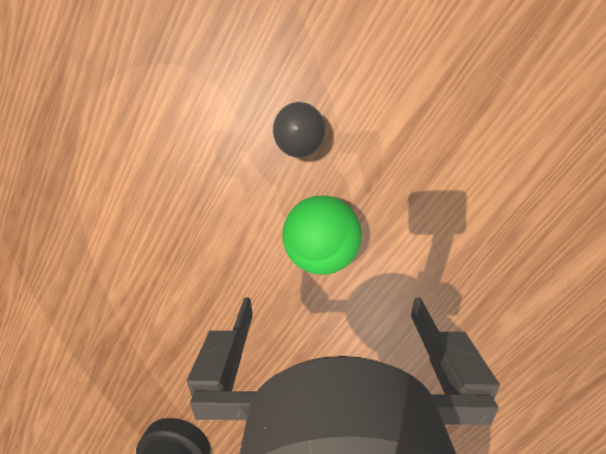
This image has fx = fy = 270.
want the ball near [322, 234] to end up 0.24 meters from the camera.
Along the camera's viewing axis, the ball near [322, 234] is 0.197 meters out.
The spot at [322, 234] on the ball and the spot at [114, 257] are 0.238 meters apart.
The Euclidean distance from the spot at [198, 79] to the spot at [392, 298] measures 0.275 meters.
